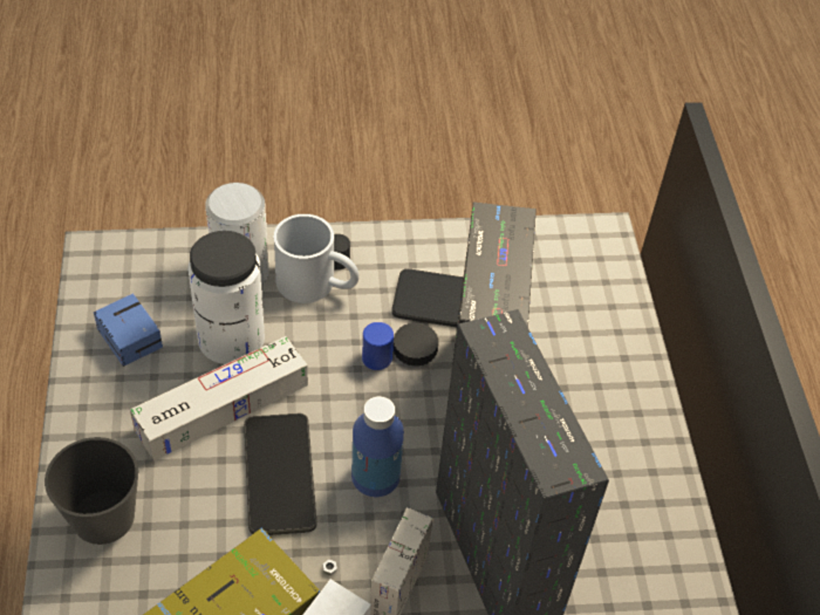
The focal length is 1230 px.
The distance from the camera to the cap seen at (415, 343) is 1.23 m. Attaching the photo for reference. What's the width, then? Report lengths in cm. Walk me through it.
Distance ≈ 123.0 cm (your figure)
Opposite edges: (393, 341), (437, 346)
Span in pixels = √((437 - 393)² + (346 - 341)²) = 44 px
Physical span = distance × span in pixels / focal length = 123.0 × 44 / 1230 = 4.4 cm
